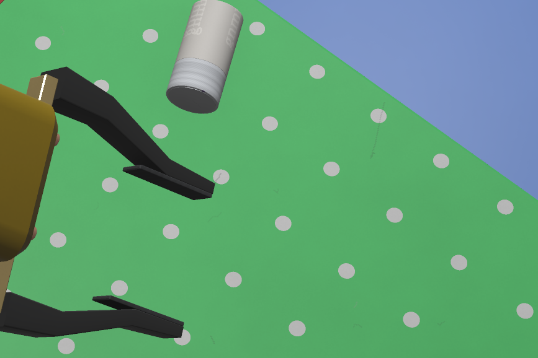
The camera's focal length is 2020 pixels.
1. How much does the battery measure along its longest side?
About 5.5 cm
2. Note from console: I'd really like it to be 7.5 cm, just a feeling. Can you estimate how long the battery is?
About 5.5 cm
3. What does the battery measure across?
About 2.6 cm
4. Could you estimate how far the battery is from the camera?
About 96.6 cm
